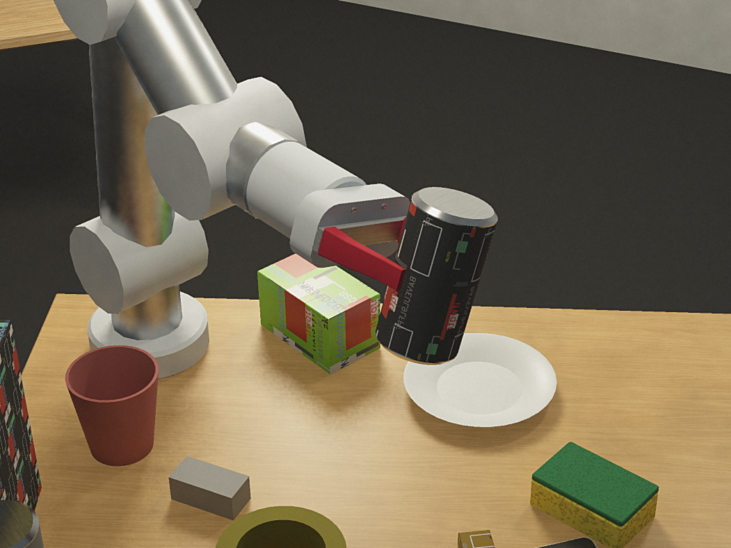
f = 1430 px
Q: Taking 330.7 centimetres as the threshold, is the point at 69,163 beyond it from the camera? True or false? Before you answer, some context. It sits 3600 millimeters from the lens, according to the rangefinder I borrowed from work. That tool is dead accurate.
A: true
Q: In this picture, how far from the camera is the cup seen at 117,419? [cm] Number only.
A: 151.6
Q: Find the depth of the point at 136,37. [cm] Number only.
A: 140.6
